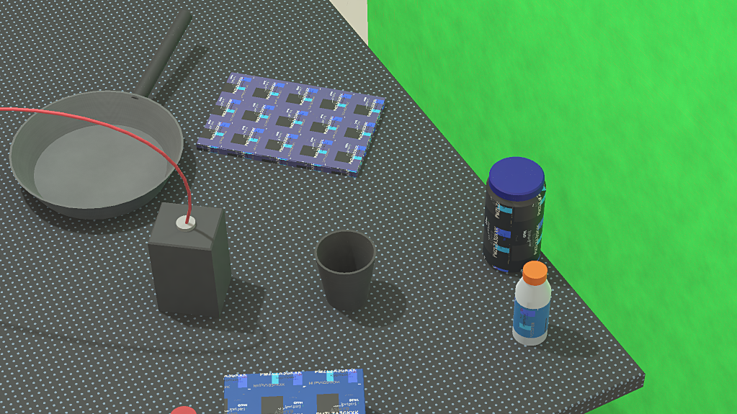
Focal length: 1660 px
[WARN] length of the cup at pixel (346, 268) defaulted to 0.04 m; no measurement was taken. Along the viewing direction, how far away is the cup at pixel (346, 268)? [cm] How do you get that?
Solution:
Physical size ≈ 10.3 cm
Opposite edges: (339, 230), (360, 307)
Size in pixels = √((360 - 339)² + (307 - 230)²) = 80 px
Distance = focal length × physical size / size in pixels = 1660 × 10.3 / 80 = 213.7 cm
